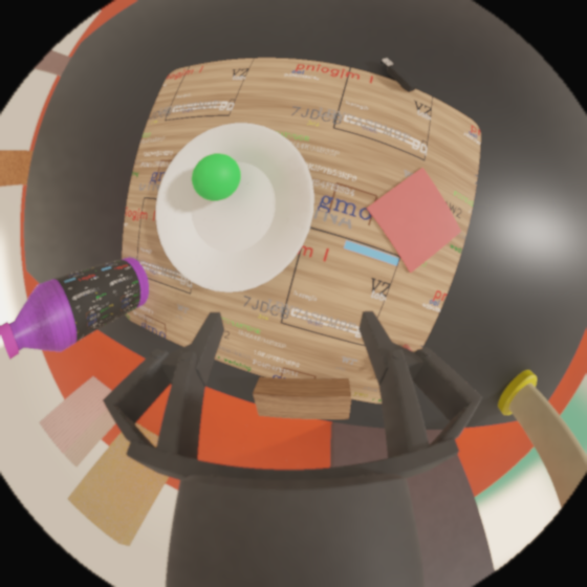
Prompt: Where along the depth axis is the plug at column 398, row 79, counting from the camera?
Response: About 0.115 m

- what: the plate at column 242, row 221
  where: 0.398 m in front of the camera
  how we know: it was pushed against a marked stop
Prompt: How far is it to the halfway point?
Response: 0.199 m

